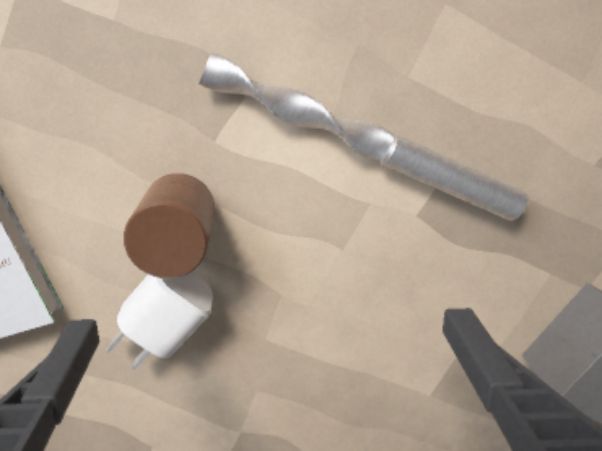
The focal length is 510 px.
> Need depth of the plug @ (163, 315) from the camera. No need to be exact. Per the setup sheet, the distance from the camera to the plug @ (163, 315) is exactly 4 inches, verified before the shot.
Measured from the camera, the plug @ (163, 315) is 4 inches away.
